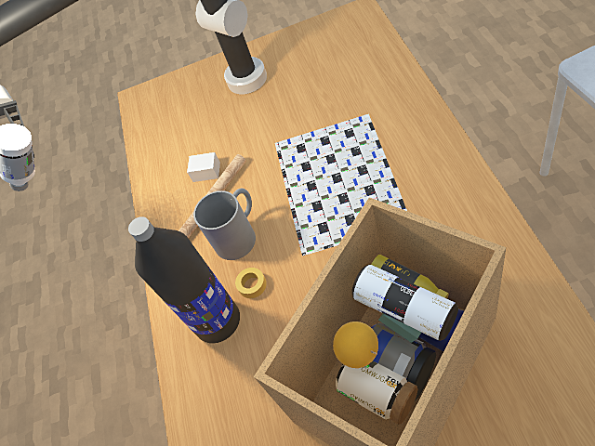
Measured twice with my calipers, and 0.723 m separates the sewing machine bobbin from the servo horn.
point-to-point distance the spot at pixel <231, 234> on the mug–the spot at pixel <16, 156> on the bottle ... 0.37 m
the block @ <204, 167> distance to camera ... 1.183 m
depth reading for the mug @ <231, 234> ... 1.017 m
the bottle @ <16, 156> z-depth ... 0.904 m
